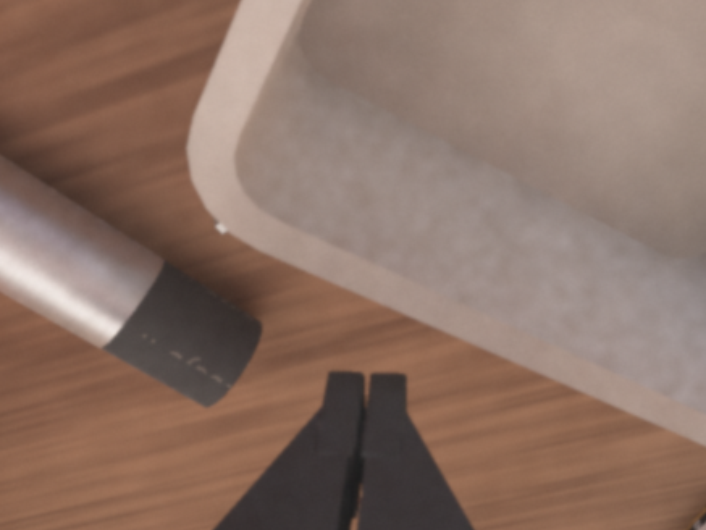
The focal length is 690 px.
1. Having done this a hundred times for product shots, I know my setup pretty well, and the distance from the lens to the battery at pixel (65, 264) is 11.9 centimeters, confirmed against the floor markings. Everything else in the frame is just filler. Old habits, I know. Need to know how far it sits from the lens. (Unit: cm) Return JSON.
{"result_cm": 11.9}
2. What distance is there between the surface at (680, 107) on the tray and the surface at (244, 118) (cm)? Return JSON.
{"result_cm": 7.5}
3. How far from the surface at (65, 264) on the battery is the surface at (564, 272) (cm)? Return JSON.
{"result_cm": 8}
